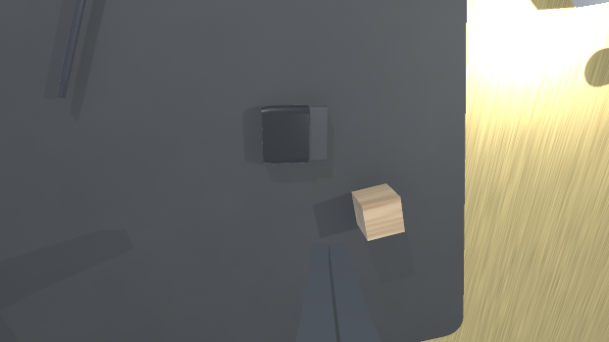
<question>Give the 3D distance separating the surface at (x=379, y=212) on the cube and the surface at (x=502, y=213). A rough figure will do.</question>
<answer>11 cm.</answer>
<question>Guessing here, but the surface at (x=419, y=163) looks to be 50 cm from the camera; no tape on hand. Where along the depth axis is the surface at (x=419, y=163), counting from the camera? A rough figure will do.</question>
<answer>24 cm.</answer>
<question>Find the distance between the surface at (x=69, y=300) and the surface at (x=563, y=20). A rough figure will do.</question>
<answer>38 cm.</answer>
